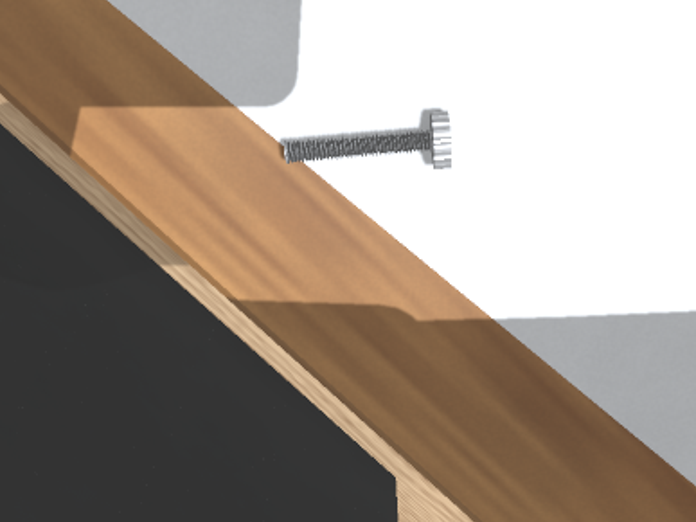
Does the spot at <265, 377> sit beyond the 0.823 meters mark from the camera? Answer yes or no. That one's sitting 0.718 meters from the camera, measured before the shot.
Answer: no
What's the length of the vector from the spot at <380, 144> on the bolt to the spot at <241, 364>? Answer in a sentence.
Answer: I get 0.584 meters.
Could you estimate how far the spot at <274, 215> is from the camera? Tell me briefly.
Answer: Depth: 0.14 meters.
